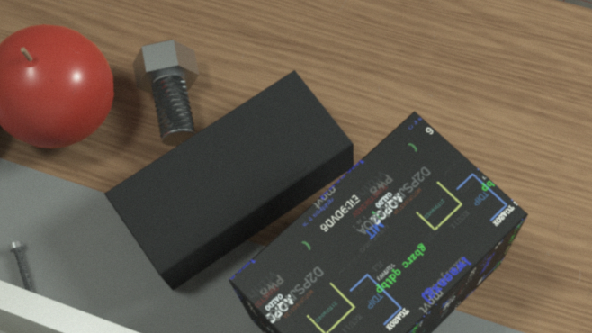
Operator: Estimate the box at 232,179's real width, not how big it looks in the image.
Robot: 6.2 centimeters.
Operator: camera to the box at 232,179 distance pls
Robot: 46 centimeters.
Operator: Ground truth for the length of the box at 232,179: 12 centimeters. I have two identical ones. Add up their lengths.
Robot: 24 centimeters.
